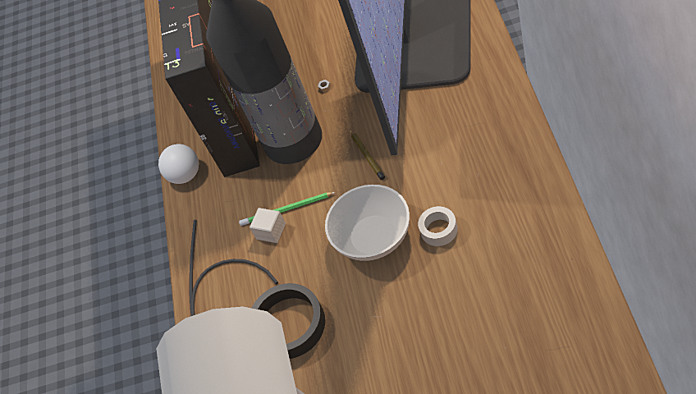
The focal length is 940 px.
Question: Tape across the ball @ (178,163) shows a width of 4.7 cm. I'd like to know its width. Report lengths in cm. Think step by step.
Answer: True size ≈ 4.7 cm (given)
There's nothing to calculate: the width is 4.7 cm.
